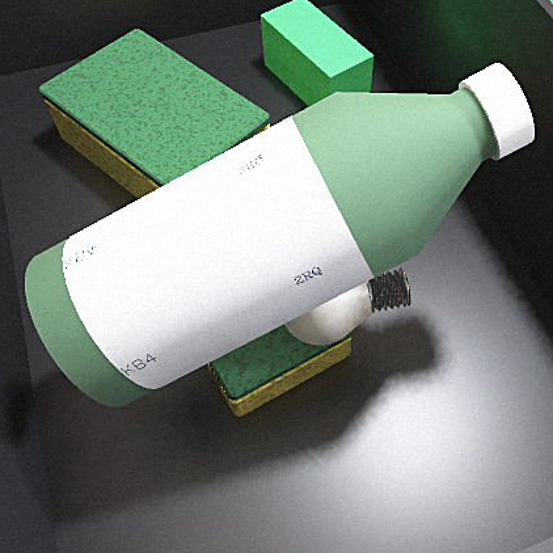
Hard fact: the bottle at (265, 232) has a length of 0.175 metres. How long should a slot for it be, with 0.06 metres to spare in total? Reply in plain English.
That comes to 0.235 metres.

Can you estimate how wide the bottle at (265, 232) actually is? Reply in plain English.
The span of the bottle at (265, 232) from edge to edge is 0.06 metres.

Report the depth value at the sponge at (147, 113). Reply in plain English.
Seen from the camera, the sponge at (147, 113) lies at a depth of 0.326 metres.

